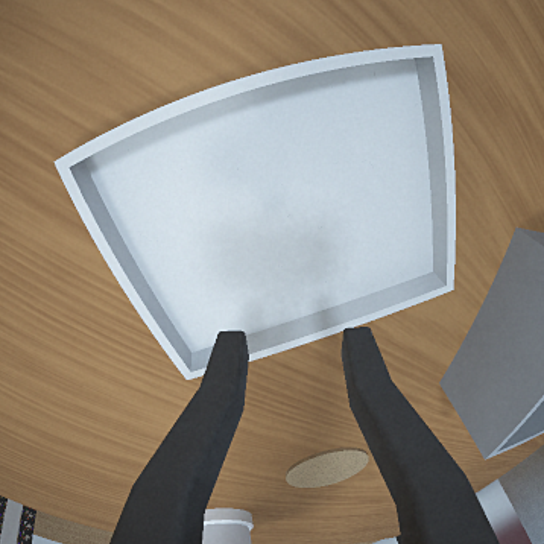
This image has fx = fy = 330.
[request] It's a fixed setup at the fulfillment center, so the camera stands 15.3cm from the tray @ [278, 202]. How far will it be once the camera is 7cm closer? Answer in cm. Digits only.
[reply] 8.3
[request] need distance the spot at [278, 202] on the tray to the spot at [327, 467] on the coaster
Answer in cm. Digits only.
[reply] 29.3
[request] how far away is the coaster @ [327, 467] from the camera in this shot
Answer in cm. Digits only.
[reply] 30.9
